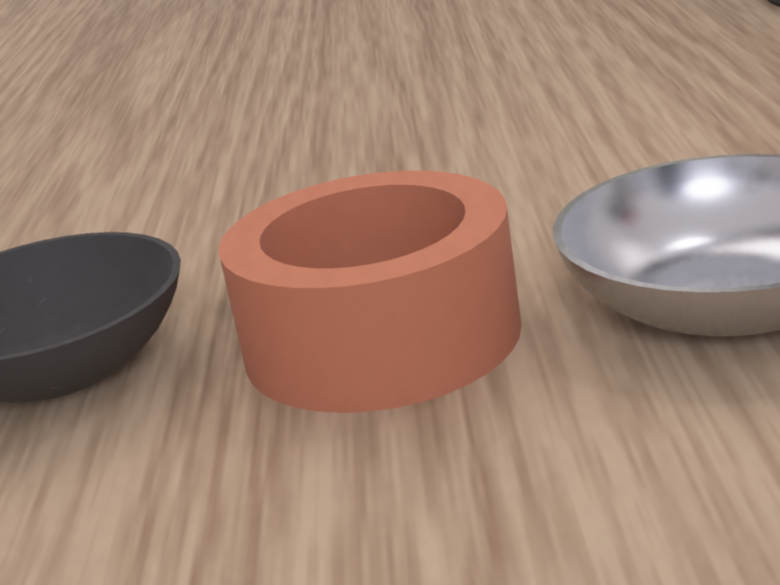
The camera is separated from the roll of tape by 0.42 meters.
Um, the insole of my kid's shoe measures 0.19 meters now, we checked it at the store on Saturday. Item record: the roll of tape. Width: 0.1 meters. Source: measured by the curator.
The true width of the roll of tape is 0.1 meters.
